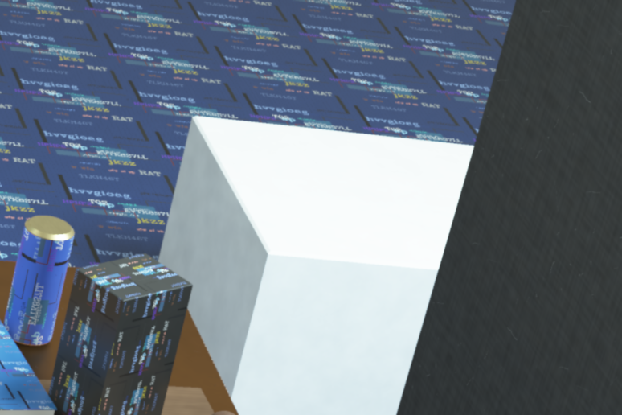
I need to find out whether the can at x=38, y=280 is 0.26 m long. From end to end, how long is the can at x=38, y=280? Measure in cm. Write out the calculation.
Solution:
Depth ≈ 289.2 cm
Edges: (24, 345), (52, 216)
Span in pixels = sqrt((52 - 24)^2 + (345 - 216)^2) = 132 px
Focal length ≈ 2740 px
True span = depth * span in pixels / focal length = 289.2 * 132 / 2740 = 13.9 cm
